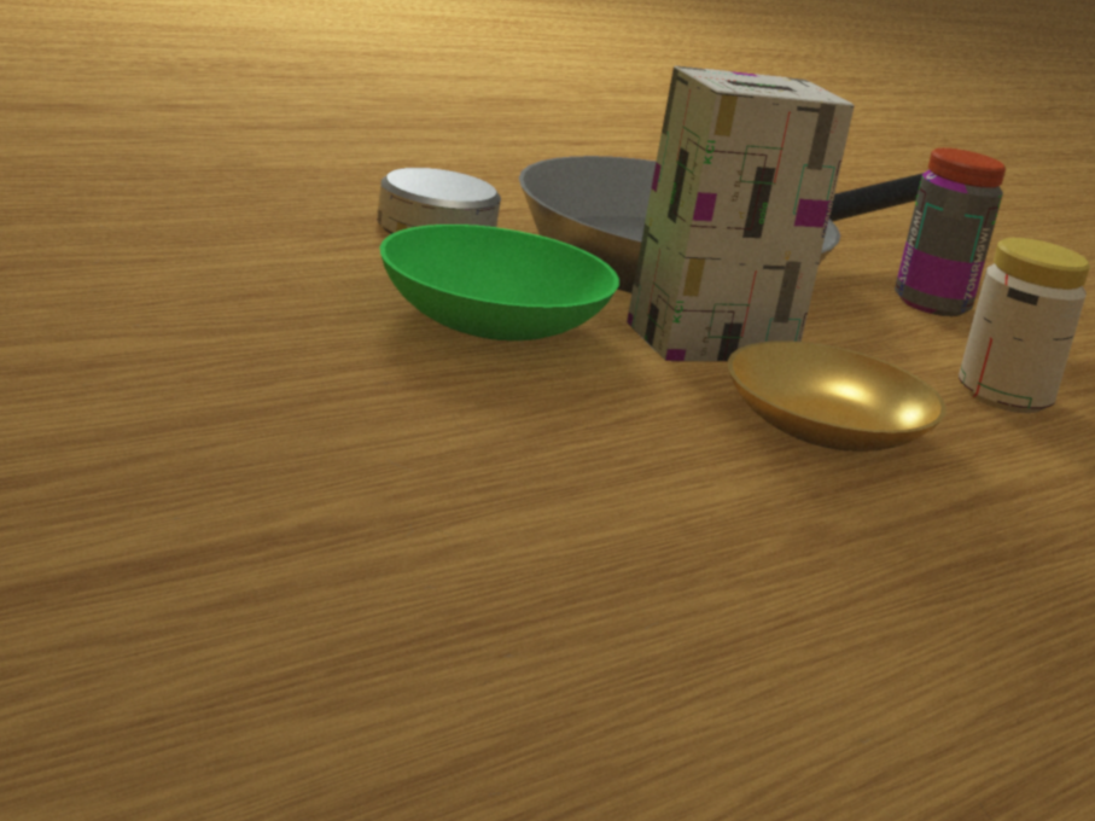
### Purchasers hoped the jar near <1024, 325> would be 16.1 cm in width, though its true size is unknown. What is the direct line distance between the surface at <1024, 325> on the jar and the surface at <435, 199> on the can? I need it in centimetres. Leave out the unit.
40.6

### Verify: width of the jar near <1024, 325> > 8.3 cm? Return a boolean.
False

